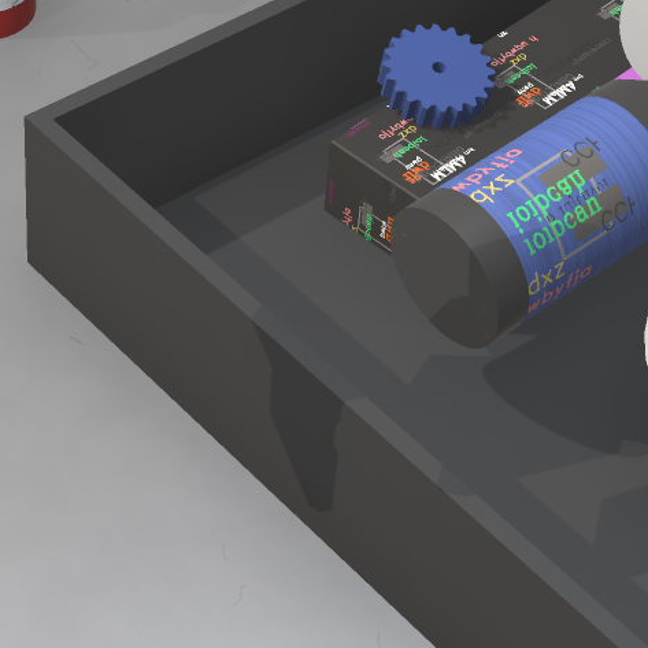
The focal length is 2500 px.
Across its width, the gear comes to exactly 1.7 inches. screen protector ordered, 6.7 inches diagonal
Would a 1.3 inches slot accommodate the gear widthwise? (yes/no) no
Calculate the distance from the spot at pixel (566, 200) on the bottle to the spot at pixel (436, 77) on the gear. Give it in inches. 4.6 inches
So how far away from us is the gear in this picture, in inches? 36.9 inches
